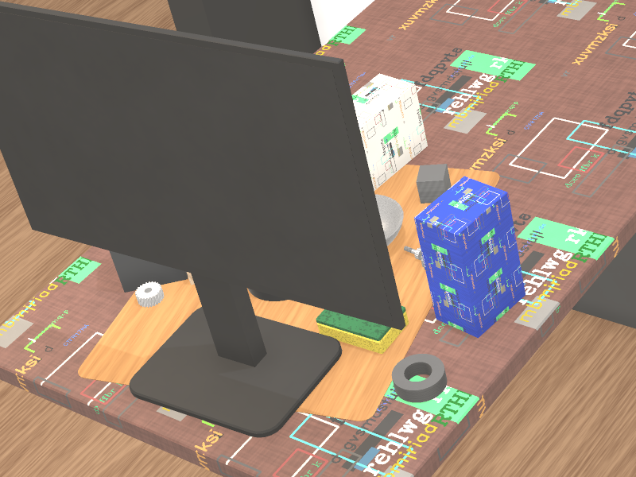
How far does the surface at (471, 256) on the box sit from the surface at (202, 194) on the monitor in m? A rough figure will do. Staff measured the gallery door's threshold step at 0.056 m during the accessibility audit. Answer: 0.3
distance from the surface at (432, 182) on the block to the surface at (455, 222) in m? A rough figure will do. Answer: 0.3
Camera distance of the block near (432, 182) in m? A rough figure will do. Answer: 2.1
